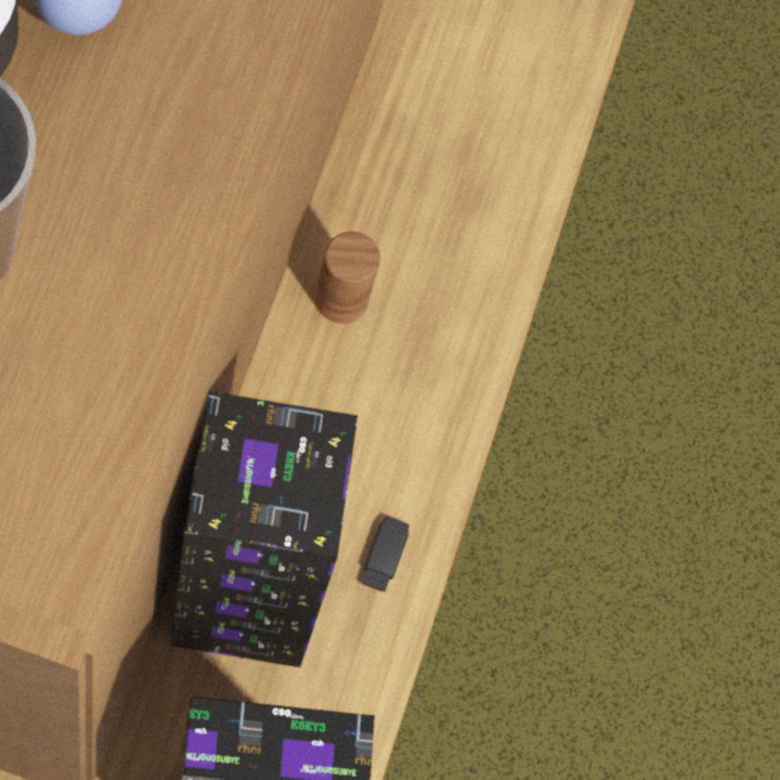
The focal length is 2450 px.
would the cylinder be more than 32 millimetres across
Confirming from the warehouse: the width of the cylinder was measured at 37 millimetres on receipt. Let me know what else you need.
Yes.
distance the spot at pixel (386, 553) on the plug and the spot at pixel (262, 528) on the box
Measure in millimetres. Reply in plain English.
Measured point to point, the spot at pixel (386, 553) on the plug and the spot at pixel (262, 528) on the box are 290 millimetres apart.
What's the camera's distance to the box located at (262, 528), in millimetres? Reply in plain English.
Relative to the camera, the box located at (262, 528) sits at a depth of 1445 millimetres.
